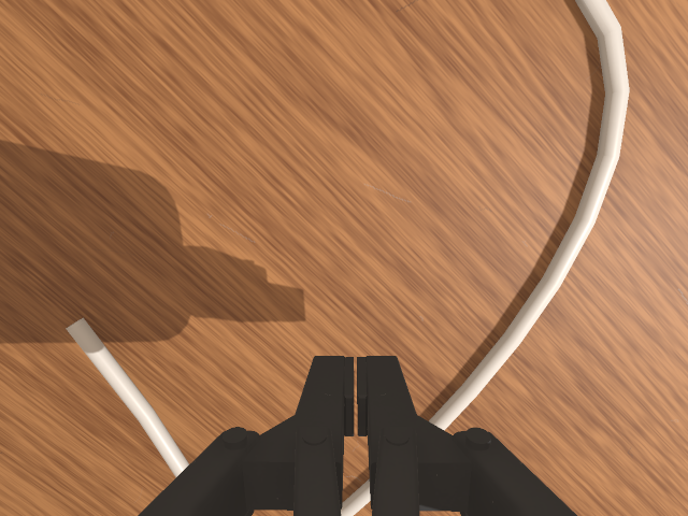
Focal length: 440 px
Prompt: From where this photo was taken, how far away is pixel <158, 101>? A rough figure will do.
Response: 13 centimetres.

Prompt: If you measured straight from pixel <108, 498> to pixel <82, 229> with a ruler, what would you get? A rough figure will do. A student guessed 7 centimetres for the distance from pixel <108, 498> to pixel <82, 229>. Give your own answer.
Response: 11 centimetres.

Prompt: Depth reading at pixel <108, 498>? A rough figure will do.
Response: 17 centimetres.

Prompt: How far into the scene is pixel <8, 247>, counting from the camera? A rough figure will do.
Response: 15 centimetres.

